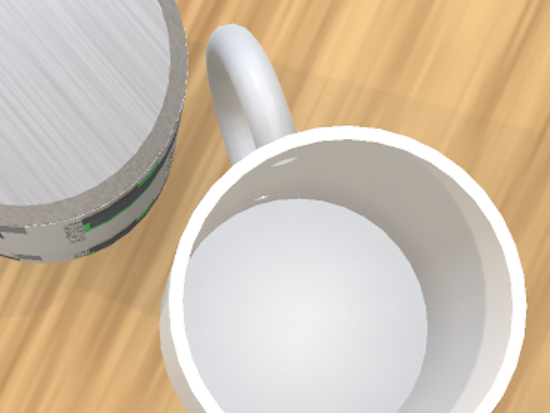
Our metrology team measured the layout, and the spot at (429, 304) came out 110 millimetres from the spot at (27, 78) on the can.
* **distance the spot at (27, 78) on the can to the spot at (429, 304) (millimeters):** 110
